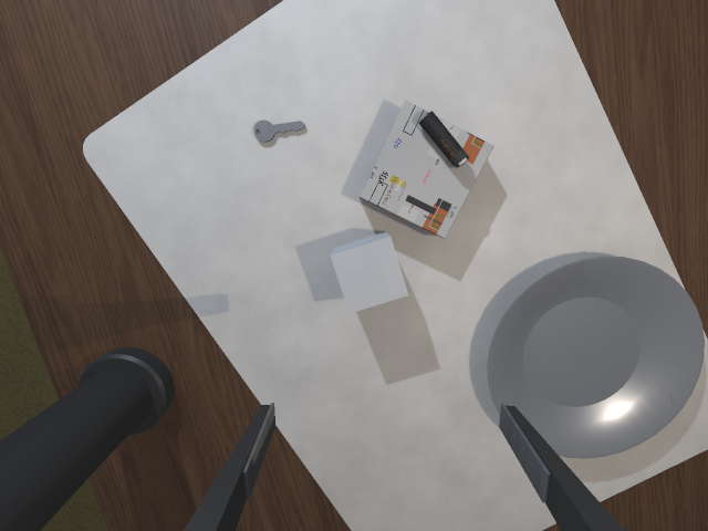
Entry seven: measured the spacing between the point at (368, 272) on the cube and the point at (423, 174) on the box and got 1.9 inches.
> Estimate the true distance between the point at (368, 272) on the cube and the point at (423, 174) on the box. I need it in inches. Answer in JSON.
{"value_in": 1.9}
